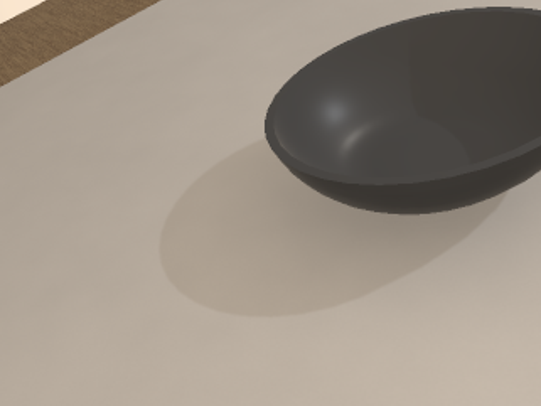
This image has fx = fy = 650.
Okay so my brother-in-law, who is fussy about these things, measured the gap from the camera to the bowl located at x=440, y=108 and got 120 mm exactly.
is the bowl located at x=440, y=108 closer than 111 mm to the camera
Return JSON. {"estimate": false}
